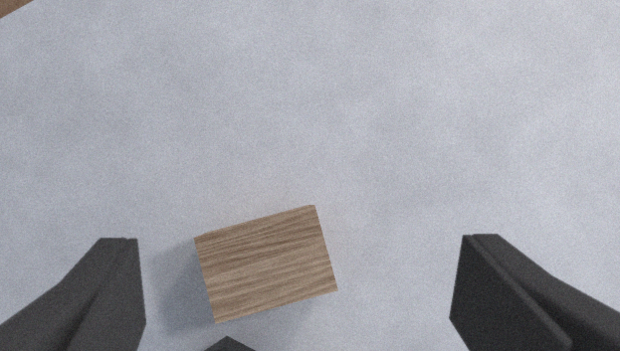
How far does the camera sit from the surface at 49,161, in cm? 25.9
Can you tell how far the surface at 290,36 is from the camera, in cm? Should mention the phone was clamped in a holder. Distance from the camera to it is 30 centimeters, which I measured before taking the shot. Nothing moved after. 30
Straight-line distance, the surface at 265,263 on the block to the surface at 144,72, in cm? 15.2
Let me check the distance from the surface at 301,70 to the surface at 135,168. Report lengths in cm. 12.6
